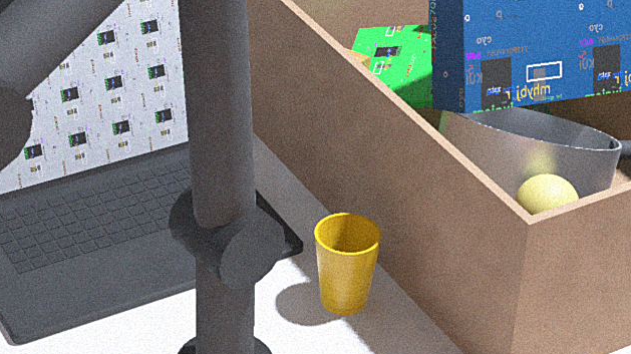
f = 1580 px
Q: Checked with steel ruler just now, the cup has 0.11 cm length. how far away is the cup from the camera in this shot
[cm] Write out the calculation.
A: 0.11 cm can't be right, so I'll go by the picture.
Real span ~ 10.7 cm
Endpoints: (348, 214), (348, 314)
Span in pixels = 314 - 214 = 100 px
Depth = focal length * real span / span in pixels = 1580 * 10.7 / 100 = 169.1 cm
